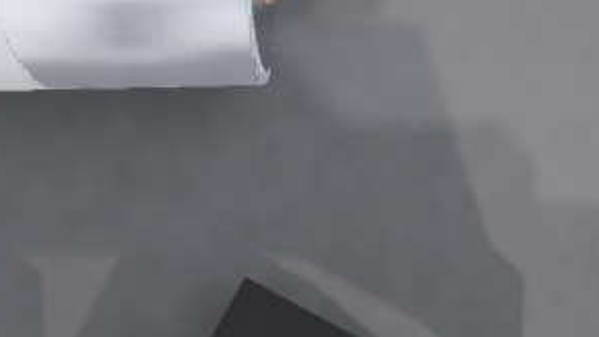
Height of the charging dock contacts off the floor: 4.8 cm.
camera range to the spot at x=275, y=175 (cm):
11.2
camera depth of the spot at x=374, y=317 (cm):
11.4
